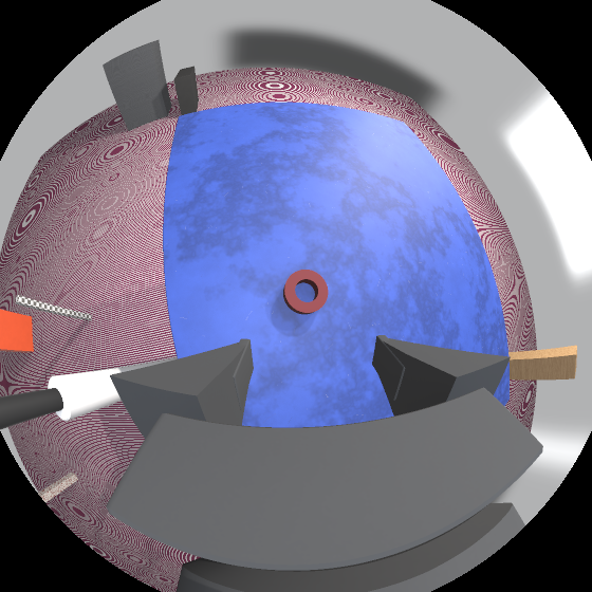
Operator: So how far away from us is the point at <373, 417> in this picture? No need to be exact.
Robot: 0.27 meters
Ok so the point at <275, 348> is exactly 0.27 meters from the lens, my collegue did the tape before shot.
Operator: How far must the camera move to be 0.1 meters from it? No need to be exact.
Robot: 0.17 meters
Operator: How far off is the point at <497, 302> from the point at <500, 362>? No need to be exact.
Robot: 0.64 meters
